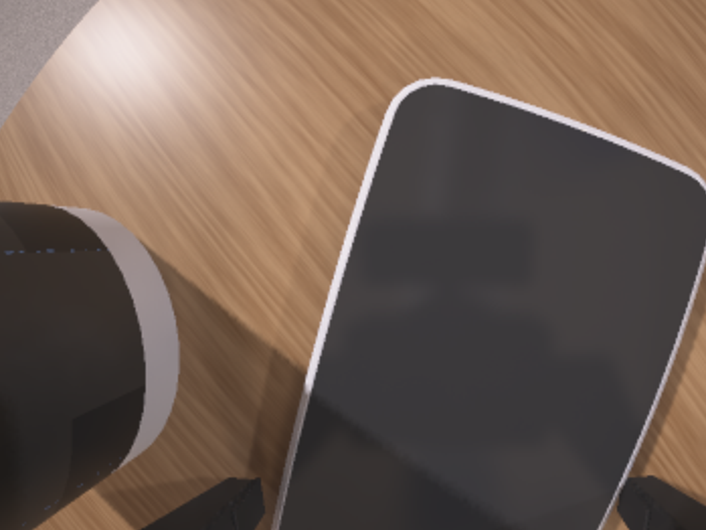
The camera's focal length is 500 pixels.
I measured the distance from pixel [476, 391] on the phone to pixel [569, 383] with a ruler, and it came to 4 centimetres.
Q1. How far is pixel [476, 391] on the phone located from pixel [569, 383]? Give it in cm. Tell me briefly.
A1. You said it's 4 centimeters.

